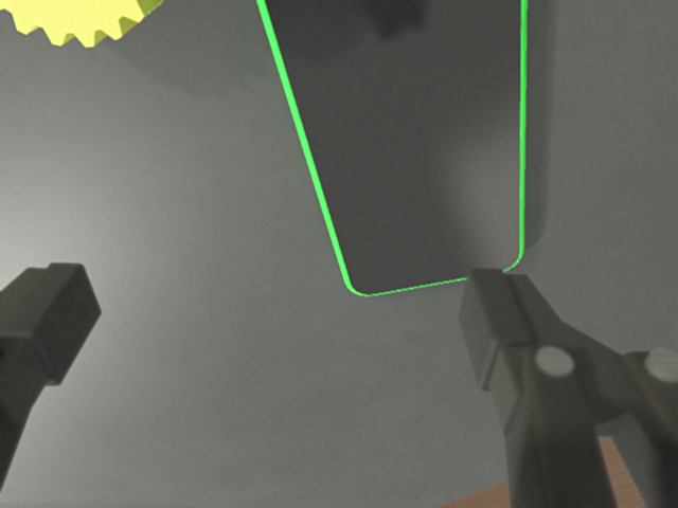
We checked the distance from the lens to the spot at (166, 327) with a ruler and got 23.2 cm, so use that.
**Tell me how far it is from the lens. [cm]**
23.2 centimeters

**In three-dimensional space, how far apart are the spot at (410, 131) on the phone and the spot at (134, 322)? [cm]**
15.9 centimeters

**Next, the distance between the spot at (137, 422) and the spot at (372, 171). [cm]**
21.9 centimeters

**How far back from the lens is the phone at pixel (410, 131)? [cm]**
16 centimeters

